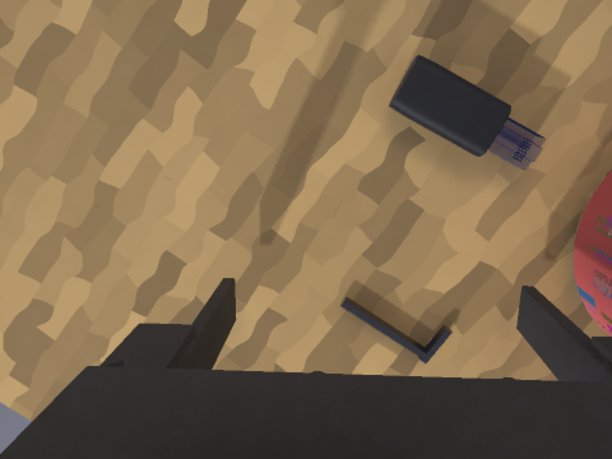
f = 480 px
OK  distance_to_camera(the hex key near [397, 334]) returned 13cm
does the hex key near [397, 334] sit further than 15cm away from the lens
No
